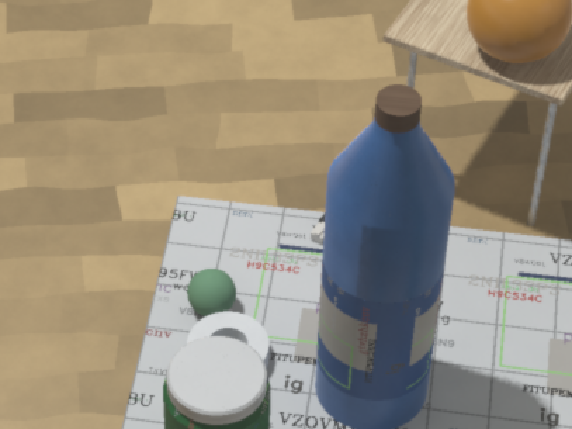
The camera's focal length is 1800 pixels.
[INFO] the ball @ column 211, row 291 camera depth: 5ft.
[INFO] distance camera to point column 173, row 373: 4ft.
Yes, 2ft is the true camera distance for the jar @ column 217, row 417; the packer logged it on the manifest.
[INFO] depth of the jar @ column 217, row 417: 2ft.
